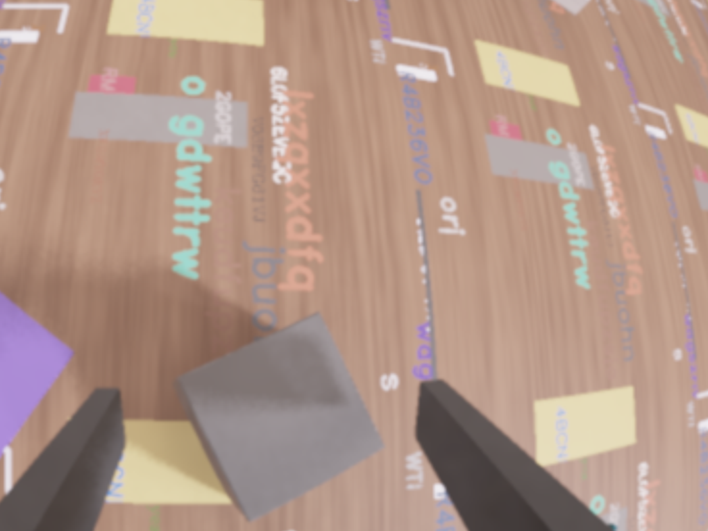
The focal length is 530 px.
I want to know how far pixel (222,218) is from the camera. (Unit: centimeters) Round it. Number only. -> 21
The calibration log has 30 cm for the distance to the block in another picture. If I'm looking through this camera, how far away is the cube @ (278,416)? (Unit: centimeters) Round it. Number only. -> 15
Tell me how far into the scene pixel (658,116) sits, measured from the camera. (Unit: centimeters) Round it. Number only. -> 35
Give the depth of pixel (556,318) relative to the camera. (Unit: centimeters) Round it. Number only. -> 26
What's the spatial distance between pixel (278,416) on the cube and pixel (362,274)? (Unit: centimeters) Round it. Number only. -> 9
